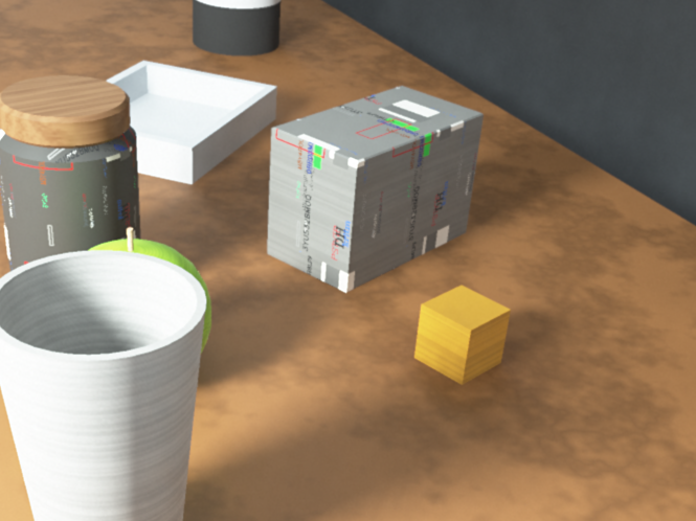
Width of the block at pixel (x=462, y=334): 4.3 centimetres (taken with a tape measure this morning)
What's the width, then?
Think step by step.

Physical span = 4.3 cm (as stated)
So the width is 4.3 cm.
